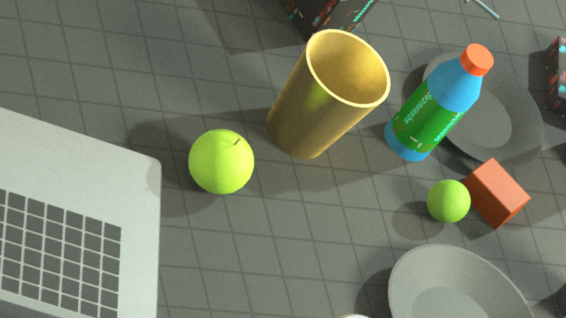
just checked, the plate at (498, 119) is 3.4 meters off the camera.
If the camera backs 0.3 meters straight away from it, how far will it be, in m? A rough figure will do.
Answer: 3.7 meters
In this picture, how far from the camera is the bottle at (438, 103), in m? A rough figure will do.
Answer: Roughly 3.2 meters
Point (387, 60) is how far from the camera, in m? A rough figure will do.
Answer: Roughly 3.4 meters
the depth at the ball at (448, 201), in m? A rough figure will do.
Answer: Roughly 3.2 meters
